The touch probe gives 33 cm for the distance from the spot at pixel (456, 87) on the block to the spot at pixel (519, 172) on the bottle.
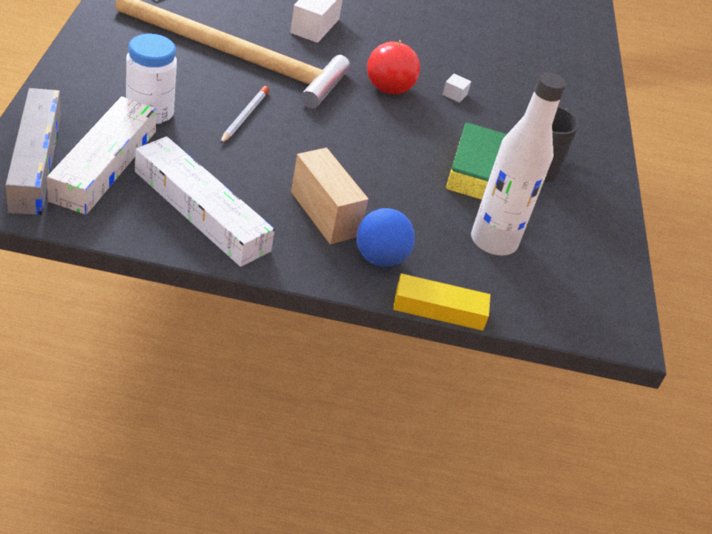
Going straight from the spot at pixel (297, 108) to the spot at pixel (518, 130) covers 35.3 cm.
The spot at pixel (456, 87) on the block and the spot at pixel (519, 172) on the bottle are 33 cm apart.
